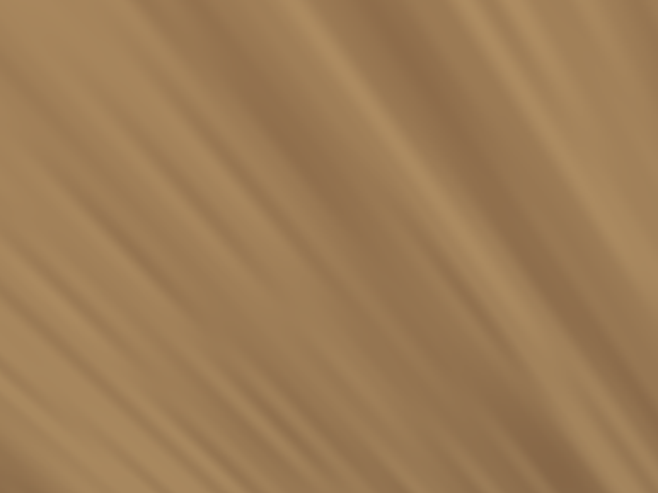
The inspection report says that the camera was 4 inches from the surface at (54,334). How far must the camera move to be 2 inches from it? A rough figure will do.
2 inches

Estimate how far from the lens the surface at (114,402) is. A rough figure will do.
4 inches

